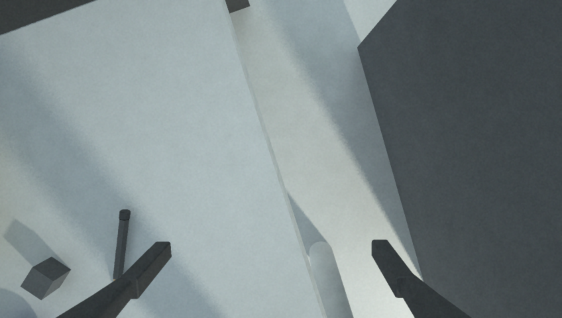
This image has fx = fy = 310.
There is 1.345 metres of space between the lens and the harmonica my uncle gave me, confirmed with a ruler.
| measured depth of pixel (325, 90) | 1.11 metres |
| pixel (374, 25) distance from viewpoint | 1.078 metres |
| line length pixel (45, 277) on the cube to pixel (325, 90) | 0.962 metres |
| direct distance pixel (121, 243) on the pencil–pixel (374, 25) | 1.057 metres |
